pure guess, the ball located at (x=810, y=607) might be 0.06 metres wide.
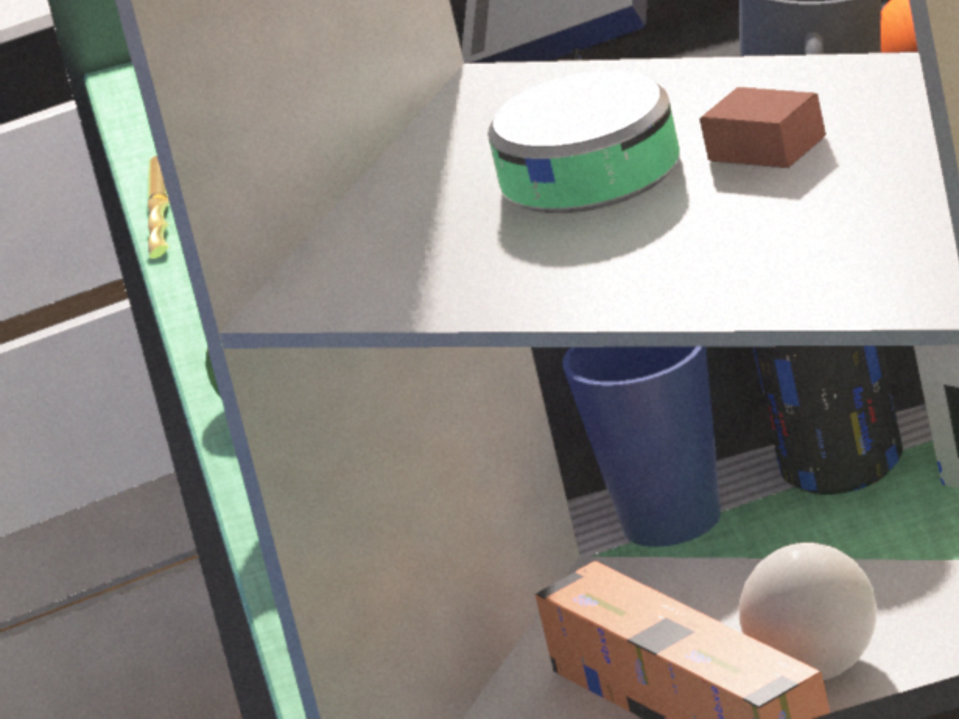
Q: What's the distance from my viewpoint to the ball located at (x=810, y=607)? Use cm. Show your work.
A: Real size ~ 6.4 cm
Edge pixels: (753, 571), (870, 637)
Apparent size = sqrt((870 - 753)**2 + (637 - 571)**2) = 134 px
Focal length ~ 4980 px
Depth = focal length * real size / apparent size = 4980 * 6.4 / 134 = 237.9 cm
